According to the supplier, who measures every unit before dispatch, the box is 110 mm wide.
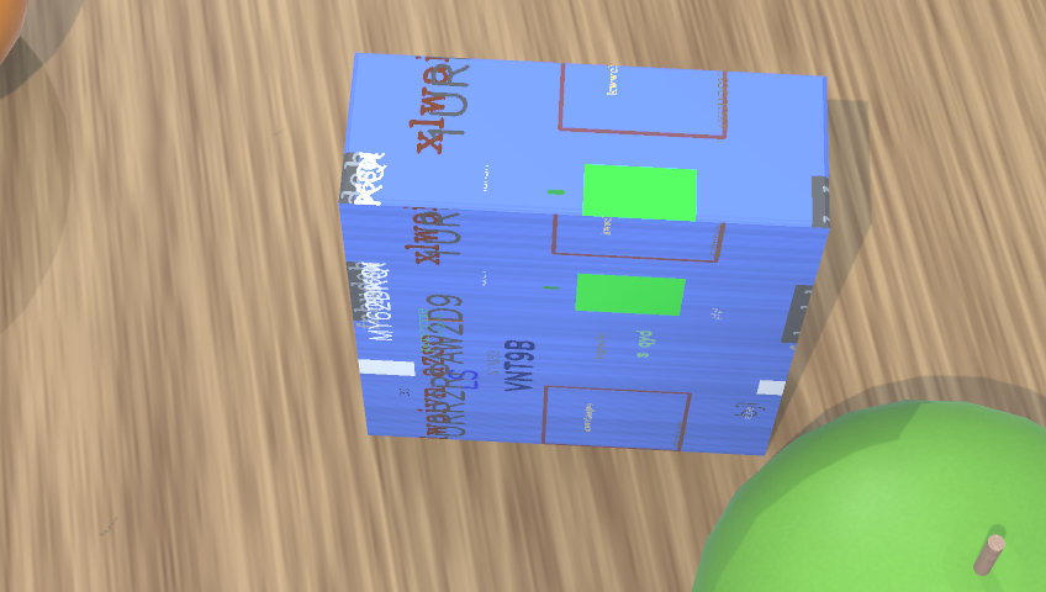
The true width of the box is 110 mm.
